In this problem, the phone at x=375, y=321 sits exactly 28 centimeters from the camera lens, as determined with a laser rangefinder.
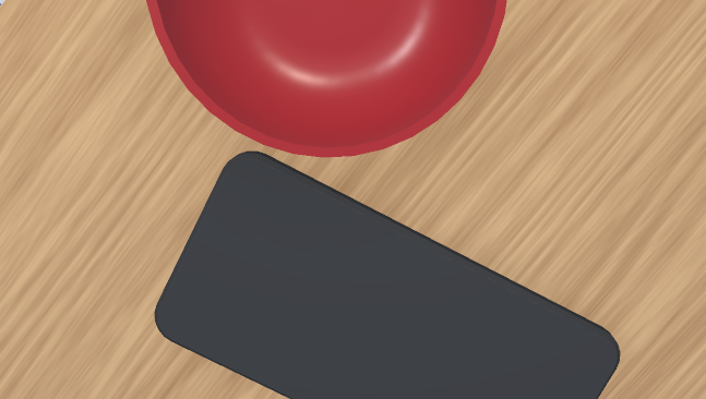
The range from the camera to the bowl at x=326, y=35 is 26.6 centimeters.
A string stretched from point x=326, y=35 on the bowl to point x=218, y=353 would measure 12.3 centimeters.
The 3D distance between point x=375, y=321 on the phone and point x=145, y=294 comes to 8.8 centimeters.
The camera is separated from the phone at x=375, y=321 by 28 centimeters.
